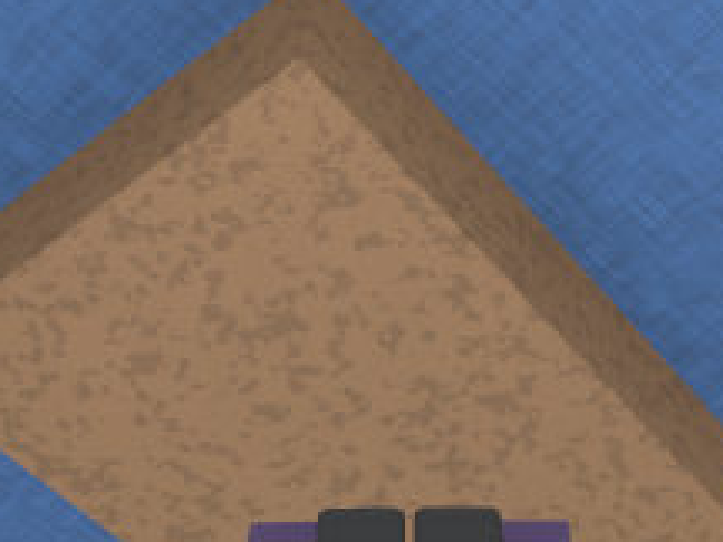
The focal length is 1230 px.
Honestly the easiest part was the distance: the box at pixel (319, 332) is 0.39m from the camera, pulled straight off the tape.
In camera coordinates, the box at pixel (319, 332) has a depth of 0.39m.
